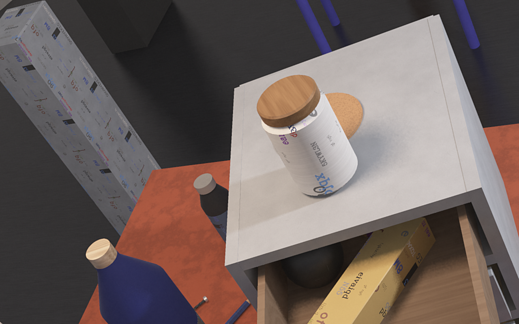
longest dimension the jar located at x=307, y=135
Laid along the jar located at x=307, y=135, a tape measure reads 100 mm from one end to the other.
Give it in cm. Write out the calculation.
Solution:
Real span ≈ 10.0 cm (your figure)
Answer: 10.0 cm
